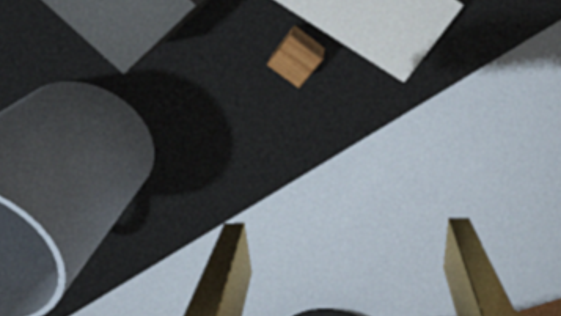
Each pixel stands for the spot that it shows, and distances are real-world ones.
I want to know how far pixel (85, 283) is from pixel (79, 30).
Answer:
9.5 inches
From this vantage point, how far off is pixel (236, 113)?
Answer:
11.5 inches
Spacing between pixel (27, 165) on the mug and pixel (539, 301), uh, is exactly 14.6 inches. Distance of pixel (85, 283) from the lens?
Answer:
15.5 inches
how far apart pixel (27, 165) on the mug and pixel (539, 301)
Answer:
14.6 inches
